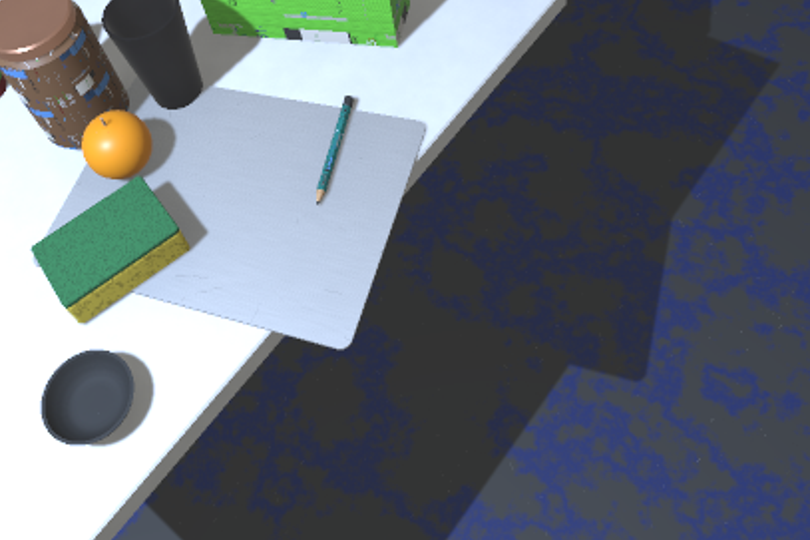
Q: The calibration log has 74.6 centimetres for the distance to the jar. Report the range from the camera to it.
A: 74.6 centimetres
